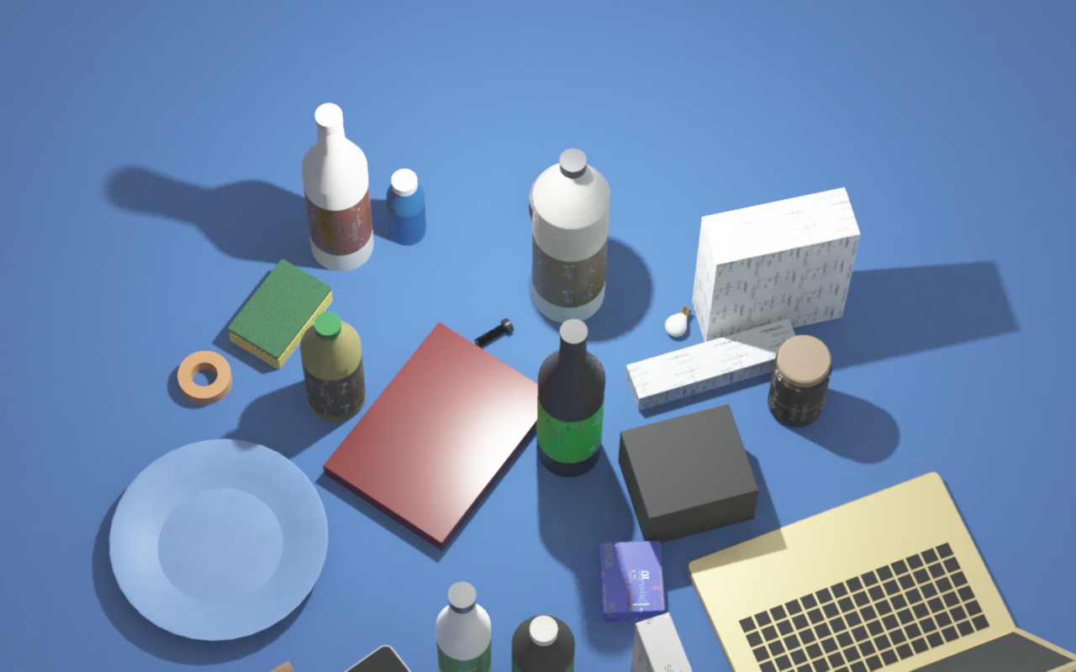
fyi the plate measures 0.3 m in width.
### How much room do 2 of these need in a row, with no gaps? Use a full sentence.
That comes to 0.6 m.

